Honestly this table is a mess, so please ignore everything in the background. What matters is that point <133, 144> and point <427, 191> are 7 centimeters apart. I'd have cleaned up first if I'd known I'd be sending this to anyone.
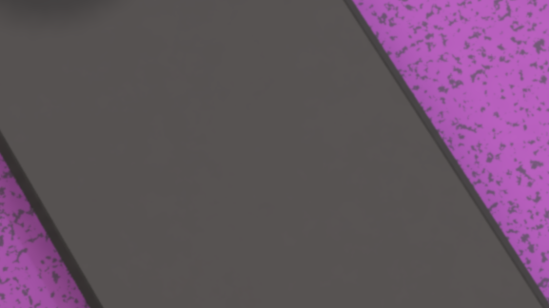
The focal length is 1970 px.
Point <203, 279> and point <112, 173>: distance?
3.3 centimeters
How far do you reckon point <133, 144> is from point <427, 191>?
7 centimeters
